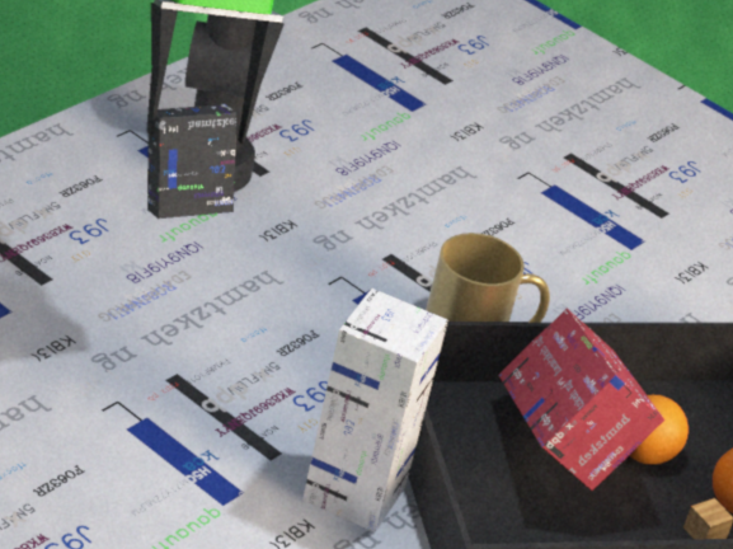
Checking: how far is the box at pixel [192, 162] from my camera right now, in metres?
The camera is 1.89 m from the box at pixel [192, 162].
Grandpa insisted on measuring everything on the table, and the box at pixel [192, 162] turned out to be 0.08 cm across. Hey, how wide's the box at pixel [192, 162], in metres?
Roughly 0.08 m. The 0.08 cm figure must have the wrong number or unit.
